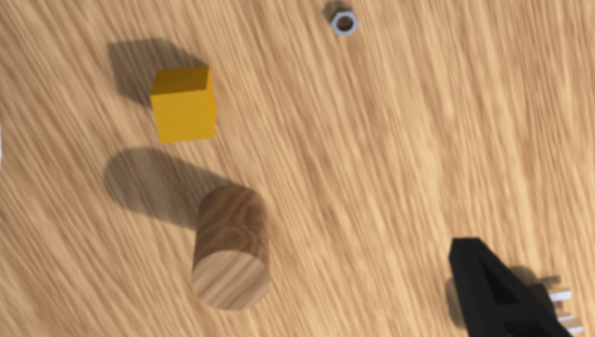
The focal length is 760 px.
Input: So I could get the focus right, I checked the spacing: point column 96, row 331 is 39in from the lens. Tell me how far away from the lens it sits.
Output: 39in.
